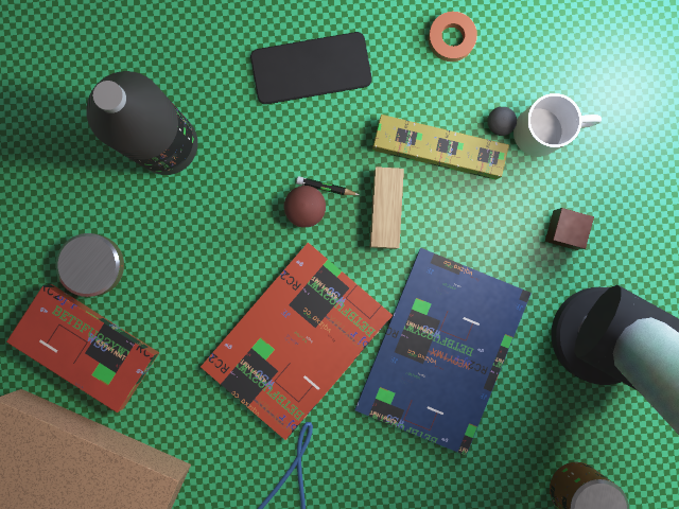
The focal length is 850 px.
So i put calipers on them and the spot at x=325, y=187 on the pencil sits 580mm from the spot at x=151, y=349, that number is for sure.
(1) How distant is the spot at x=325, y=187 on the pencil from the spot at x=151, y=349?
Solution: 580mm, as you mentioned.
